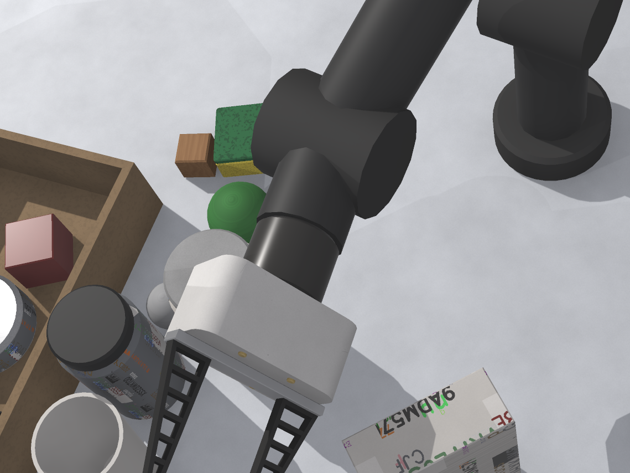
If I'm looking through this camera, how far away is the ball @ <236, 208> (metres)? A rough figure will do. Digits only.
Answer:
0.86
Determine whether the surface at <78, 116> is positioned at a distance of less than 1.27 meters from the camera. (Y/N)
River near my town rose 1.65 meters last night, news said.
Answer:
Y
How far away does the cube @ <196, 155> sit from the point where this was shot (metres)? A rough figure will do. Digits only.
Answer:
0.92
